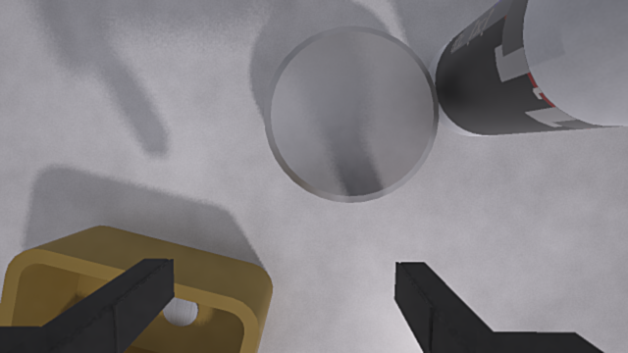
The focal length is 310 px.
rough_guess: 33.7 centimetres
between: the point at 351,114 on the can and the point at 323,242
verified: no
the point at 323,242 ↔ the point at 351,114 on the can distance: 8.2 centimetres.
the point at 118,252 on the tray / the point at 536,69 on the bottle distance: 19.5 centimetres.
